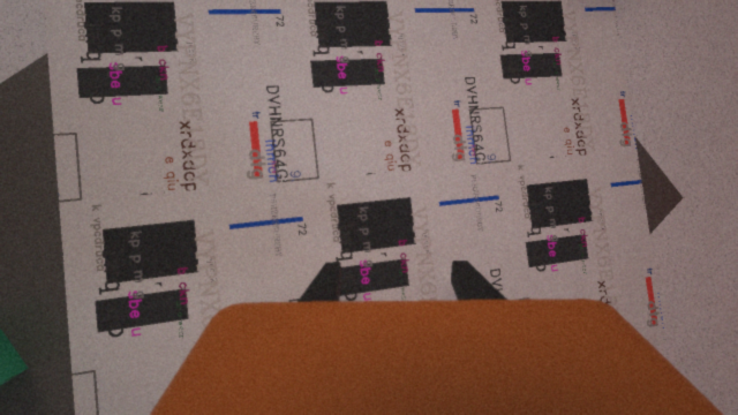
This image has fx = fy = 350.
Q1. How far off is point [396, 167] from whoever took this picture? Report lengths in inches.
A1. 7.1 inches

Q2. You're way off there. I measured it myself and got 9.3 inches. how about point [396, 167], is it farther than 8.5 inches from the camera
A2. yes

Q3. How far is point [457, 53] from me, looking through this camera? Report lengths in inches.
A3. 9.8 inches

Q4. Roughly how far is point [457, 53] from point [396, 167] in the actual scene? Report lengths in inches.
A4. 3.7 inches

